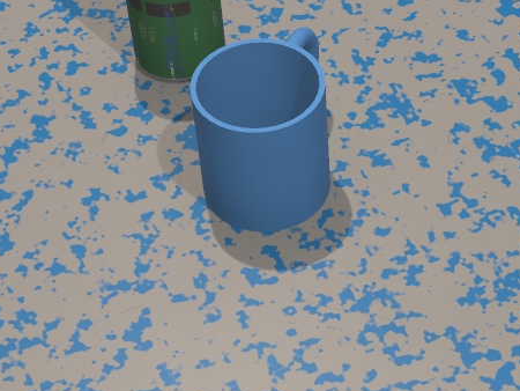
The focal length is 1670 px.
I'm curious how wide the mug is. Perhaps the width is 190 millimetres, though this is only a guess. 67 millimetres.
